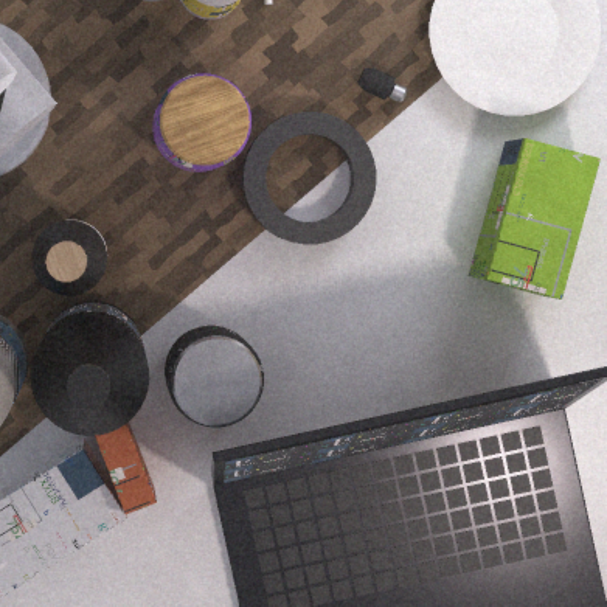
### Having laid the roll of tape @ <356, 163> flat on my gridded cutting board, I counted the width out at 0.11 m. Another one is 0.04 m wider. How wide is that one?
It works out to 0.15 m.

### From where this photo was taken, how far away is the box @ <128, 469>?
That's 1.36 m.

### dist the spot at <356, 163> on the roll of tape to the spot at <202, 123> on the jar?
Straight line: 0.16 m.

